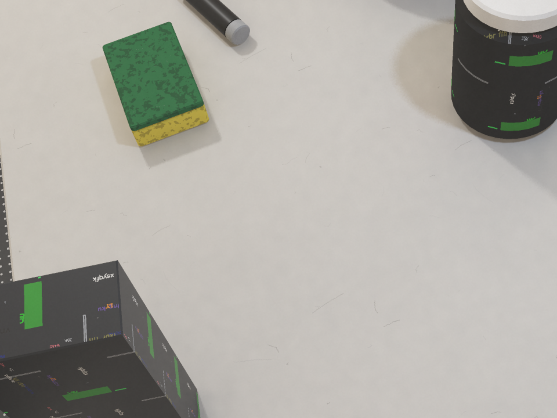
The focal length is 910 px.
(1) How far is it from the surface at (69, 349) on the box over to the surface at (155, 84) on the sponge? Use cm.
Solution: about 31.3 cm
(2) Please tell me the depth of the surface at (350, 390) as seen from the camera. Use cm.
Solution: about 57.2 cm
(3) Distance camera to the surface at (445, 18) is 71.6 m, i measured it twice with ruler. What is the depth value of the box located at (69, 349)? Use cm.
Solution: about 41.4 cm
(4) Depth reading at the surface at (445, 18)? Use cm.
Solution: Roughly 71.6 cm. The 71.6 m figure must have the wrong number or unit.
